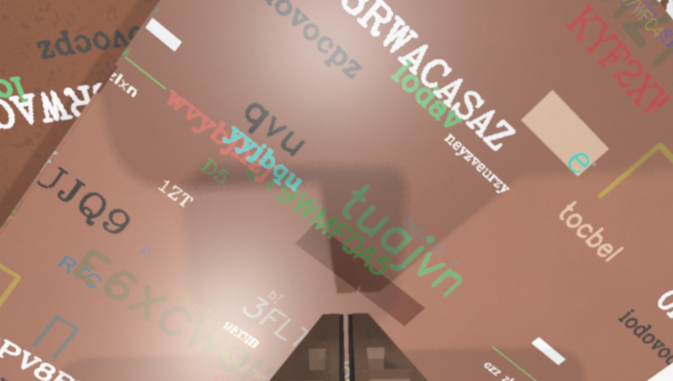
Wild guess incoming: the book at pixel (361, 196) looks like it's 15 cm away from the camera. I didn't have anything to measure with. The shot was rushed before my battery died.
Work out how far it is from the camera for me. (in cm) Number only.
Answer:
11.4
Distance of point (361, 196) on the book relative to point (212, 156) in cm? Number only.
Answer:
3.5
